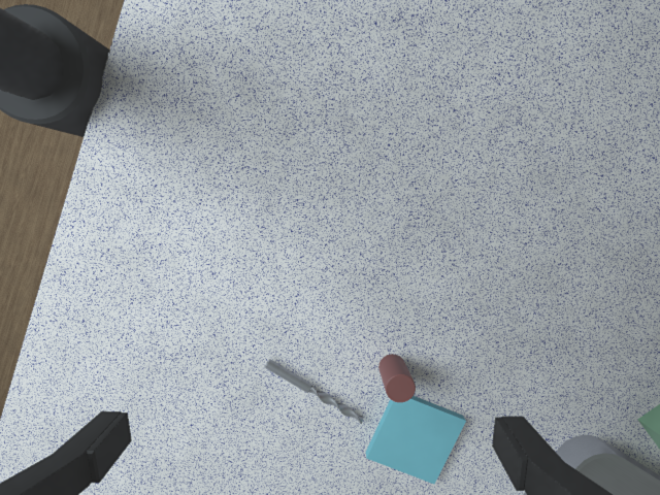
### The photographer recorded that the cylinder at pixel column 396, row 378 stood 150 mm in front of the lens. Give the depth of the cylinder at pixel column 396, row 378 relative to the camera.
150 mm

